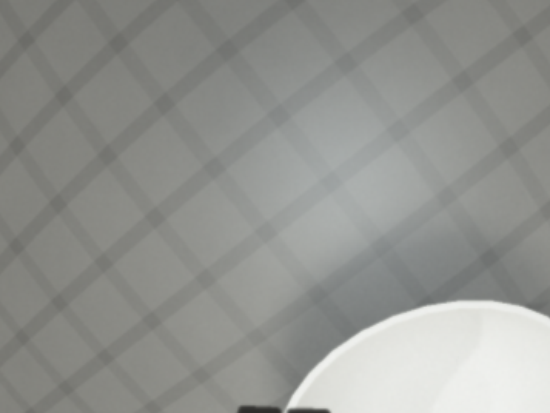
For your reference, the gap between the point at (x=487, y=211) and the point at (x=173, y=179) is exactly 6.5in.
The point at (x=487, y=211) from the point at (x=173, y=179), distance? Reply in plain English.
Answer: I get 6.5in.
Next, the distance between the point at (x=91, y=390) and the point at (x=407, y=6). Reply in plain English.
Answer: I get 11.3in.
